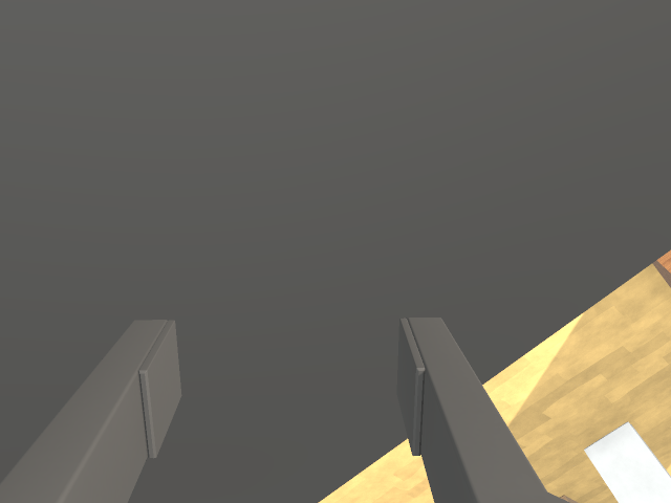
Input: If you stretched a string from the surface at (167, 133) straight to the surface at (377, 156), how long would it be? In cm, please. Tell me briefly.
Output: ~9 centimetres
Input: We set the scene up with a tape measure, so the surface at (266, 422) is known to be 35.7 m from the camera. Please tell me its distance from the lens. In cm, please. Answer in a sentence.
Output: Roughly 35.7 centimetres. The 35.7 m figure must have the wrong number or unit.
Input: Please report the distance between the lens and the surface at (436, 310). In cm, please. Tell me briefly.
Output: 33.2 centimetres, roughly.
